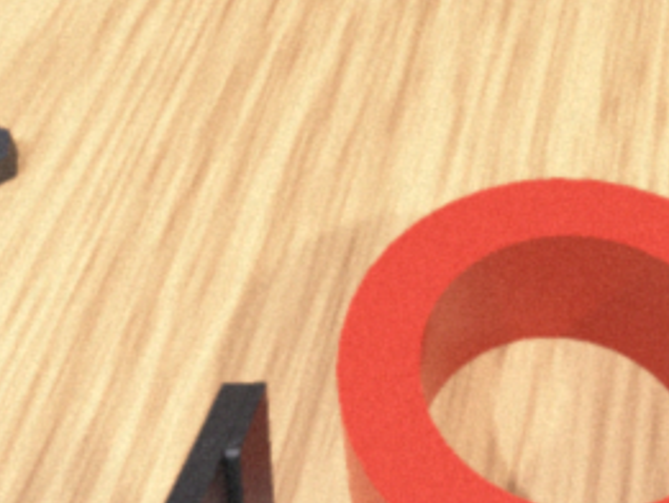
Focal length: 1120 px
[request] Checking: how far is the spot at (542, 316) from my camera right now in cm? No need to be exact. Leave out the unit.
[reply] 31
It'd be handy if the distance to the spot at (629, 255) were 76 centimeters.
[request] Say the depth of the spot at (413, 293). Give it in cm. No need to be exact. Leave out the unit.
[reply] 27
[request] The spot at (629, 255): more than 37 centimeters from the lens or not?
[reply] no
